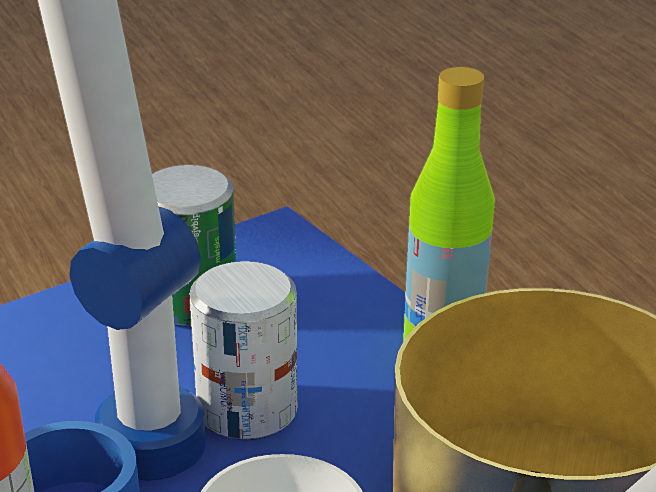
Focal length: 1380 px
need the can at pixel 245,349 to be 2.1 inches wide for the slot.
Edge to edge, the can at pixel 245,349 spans 2.8 inches.
